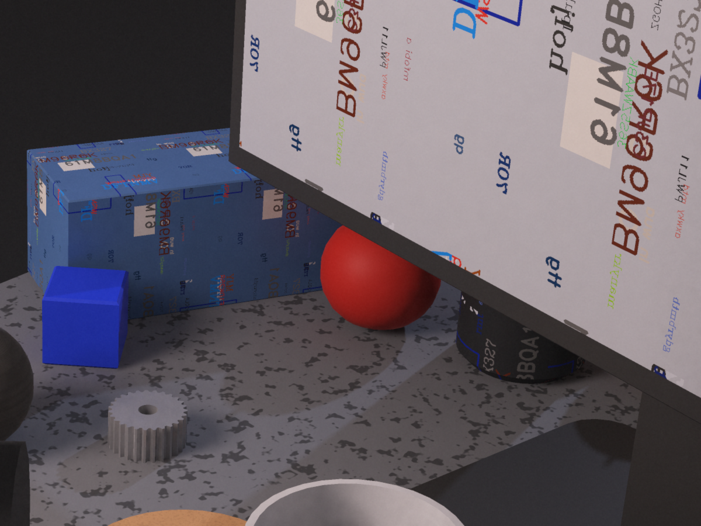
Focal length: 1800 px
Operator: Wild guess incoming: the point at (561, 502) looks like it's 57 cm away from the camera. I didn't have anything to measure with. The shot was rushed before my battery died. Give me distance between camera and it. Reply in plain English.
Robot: Along the camera's viewing axis, the point at (561, 502) is 80 cm out.
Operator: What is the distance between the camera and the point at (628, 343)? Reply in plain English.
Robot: The camera is separated from the point at (628, 343) by 73 cm.
